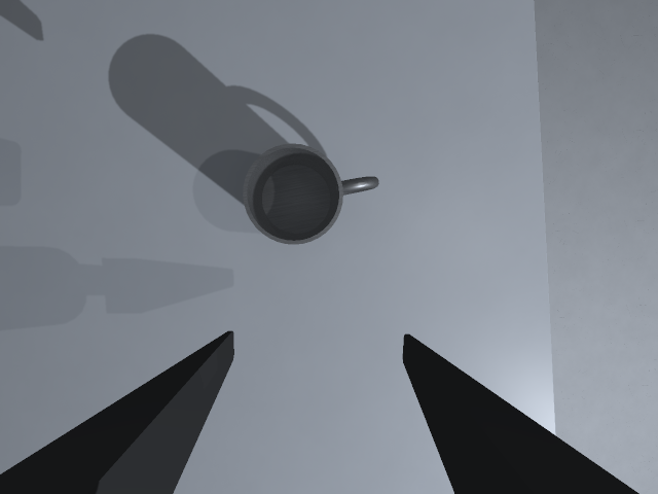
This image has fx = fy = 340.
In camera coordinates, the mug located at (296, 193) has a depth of 34 cm.
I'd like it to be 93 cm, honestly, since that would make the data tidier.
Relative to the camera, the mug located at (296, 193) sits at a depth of 34 cm.
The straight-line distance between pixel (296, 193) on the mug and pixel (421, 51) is 19 cm.
